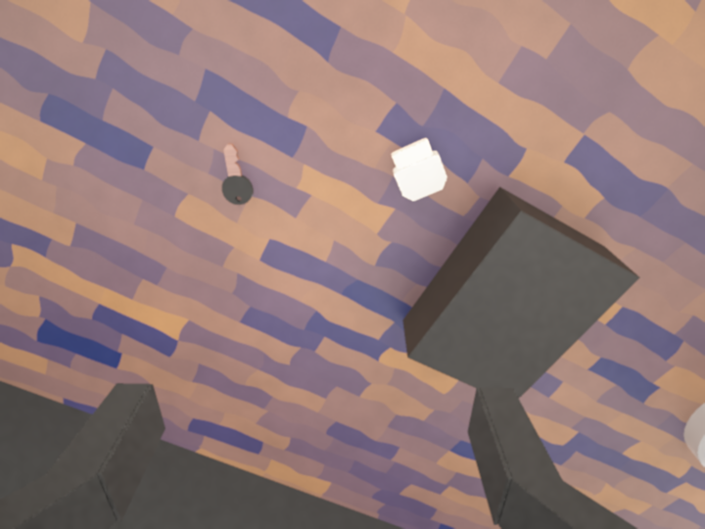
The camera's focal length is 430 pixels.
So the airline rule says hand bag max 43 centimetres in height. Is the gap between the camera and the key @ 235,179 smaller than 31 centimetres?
yes

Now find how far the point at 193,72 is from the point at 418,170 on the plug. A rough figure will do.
about 14 centimetres

